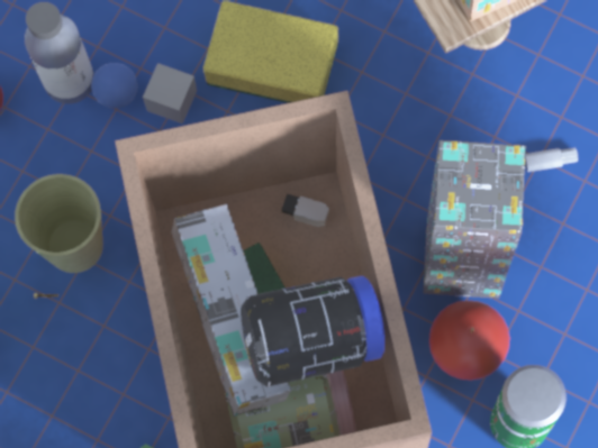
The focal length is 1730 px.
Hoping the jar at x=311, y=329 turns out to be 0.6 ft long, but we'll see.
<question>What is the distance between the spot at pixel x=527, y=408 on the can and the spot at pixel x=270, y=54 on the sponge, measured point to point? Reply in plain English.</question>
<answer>About 1.4 ft, straight-line.</answer>
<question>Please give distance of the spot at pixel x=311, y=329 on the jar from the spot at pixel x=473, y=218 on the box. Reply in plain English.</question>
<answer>0.5 ft</answer>
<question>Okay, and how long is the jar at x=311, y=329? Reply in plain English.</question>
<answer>0.4 ft or so.</answer>
